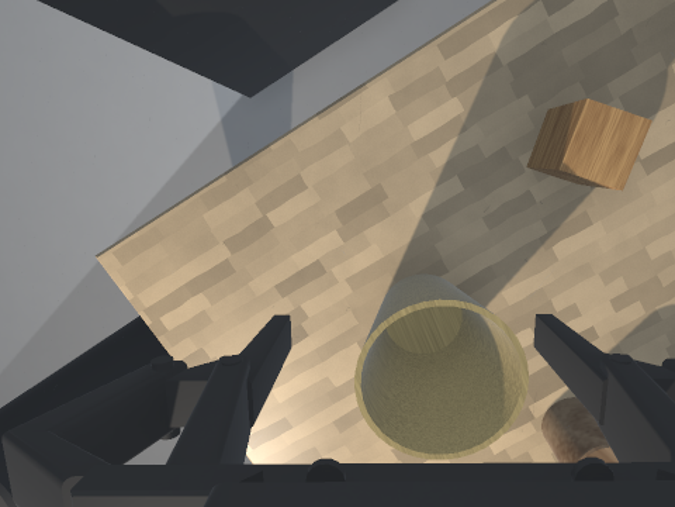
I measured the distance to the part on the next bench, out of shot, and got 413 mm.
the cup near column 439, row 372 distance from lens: 271 mm.
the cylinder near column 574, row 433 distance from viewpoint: 263 mm.
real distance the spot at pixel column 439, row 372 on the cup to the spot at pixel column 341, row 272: 88 mm.
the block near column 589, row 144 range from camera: 212 mm.
